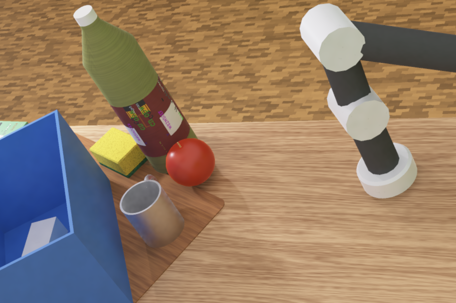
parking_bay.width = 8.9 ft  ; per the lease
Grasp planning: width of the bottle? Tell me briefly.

It's about 0.3 ft across.

